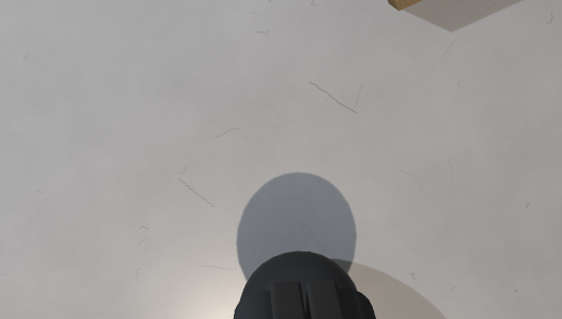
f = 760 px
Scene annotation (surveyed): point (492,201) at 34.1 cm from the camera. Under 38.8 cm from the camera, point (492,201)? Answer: Yes
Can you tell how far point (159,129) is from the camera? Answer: The camera is 32 cm from point (159,129).
